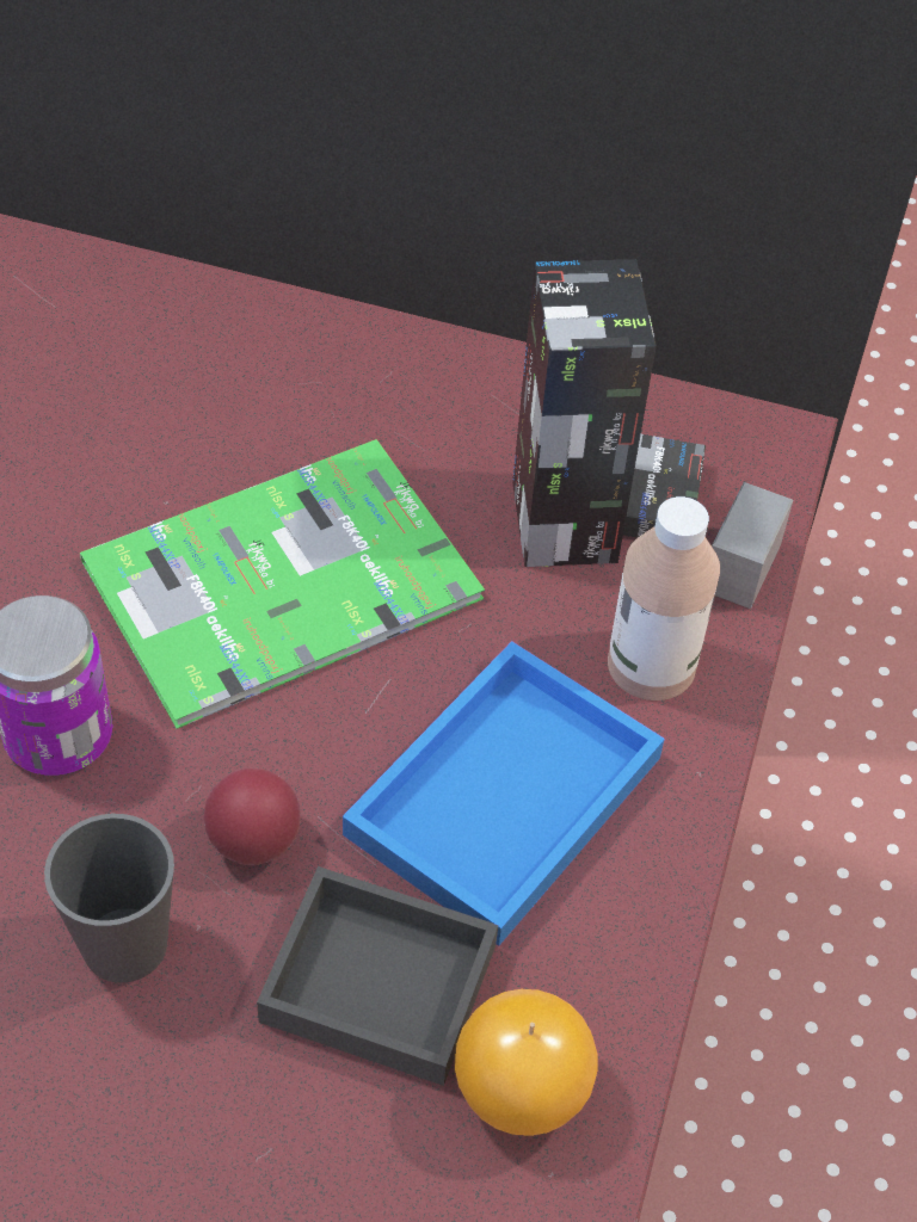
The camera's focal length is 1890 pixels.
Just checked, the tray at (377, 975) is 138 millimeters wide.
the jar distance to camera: 1337 millimeters
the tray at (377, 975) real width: 138 millimeters
